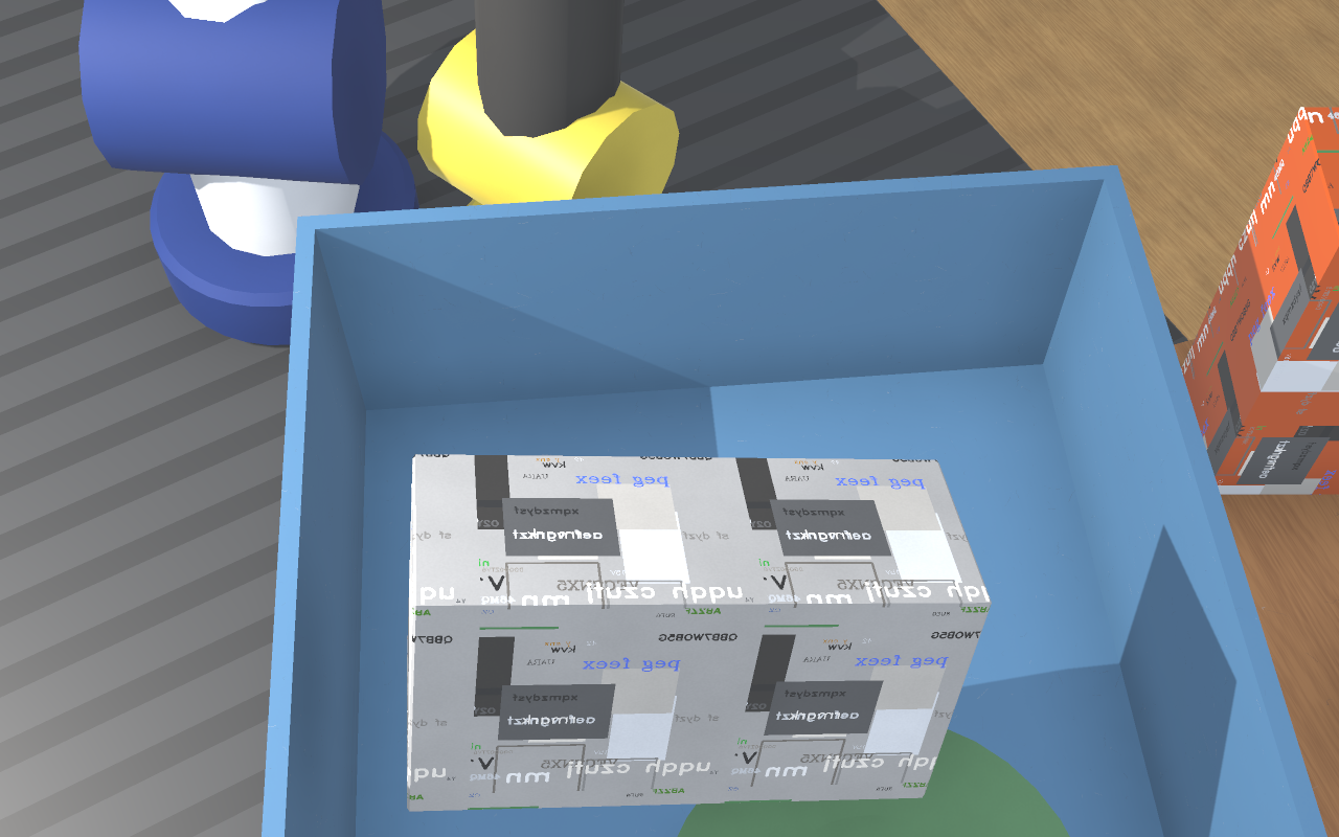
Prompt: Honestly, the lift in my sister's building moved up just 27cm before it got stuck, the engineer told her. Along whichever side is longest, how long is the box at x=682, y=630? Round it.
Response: 17cm

